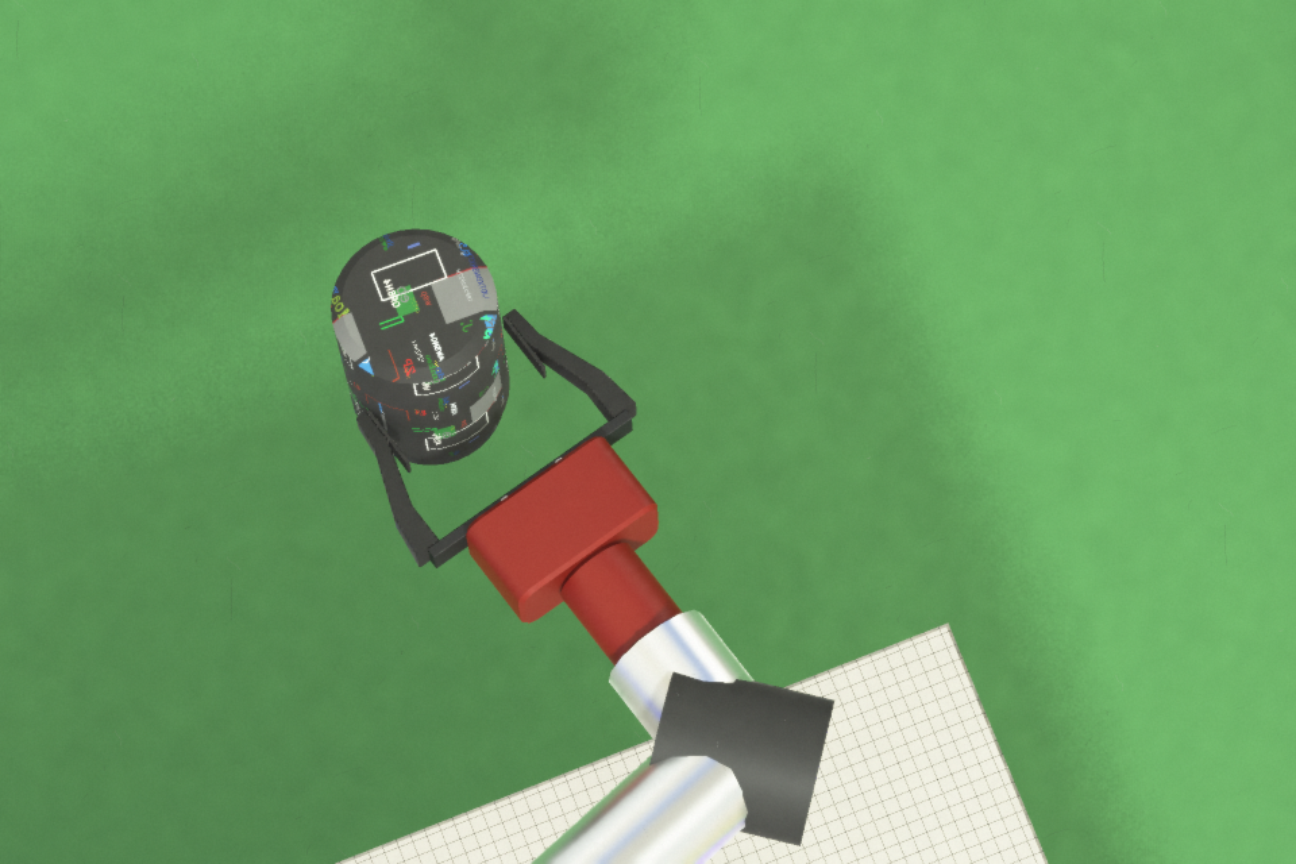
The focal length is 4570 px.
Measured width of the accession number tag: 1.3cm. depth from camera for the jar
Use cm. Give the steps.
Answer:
Actual span: about 8.3 cm
Edge pixels: (343, 366), (501, 327)
Span in pixels = sqrt((501 - 343)^2 + (366 - 327)^2) = 163 px
Distance = focal length * actual span / span in pixels = 4570 * 8.3 / 163 = 232.7 cm
